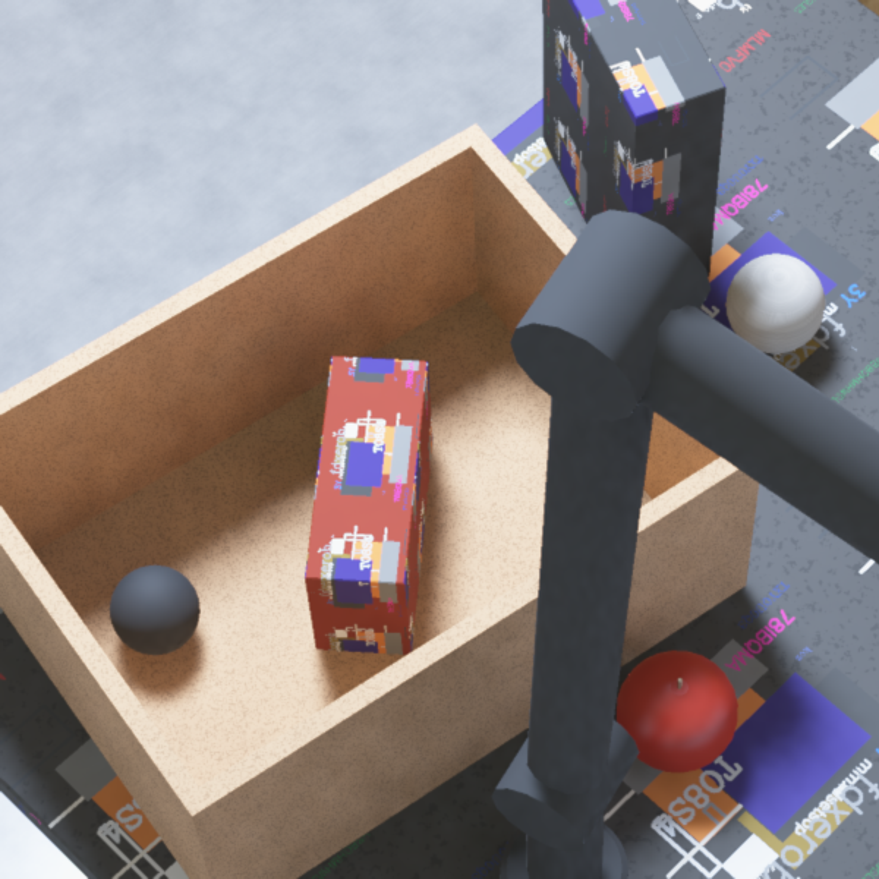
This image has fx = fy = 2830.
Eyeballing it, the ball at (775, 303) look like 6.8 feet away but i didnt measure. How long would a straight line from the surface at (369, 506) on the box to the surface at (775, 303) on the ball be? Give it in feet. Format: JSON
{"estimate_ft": 1}

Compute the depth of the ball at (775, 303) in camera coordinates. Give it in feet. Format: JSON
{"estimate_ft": 6.2}

